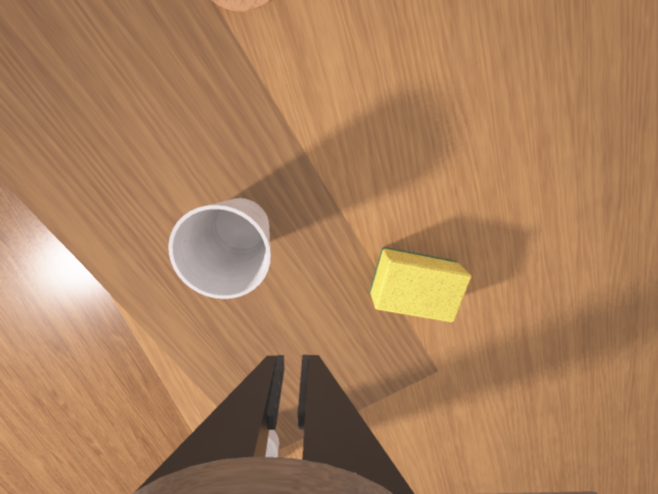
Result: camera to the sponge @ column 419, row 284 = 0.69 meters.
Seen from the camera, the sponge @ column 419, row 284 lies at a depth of 0.69 meters.
